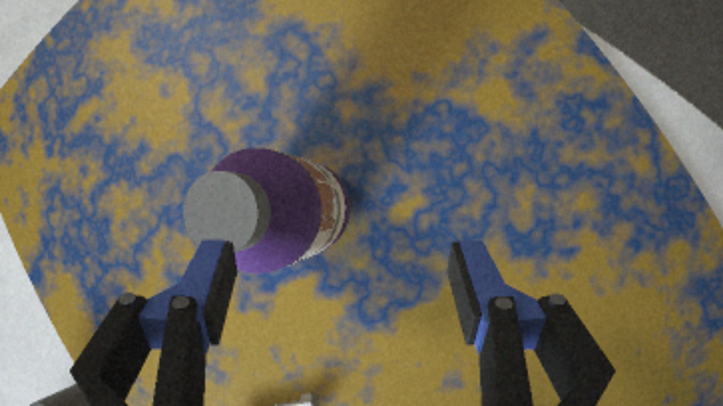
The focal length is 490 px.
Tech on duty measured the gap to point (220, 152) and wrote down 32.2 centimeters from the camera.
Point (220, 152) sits 32.2 centimeters from the camera.
